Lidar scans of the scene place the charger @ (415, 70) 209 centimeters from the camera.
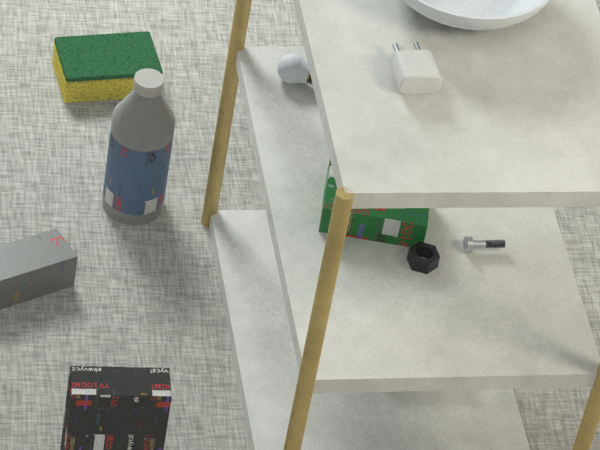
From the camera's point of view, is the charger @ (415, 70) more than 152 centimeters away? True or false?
True

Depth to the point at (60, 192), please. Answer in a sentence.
The depth of the point at (60, 192) is 258 centimeters.

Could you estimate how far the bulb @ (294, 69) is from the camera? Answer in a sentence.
The z-distance from the camera to the bulb @ (294, 69) is 238 centimeters.

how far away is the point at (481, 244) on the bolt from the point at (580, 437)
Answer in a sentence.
Going straight from the point at (481, 244) on the bolt to the point at (580, 437) covers 18 centimeters.

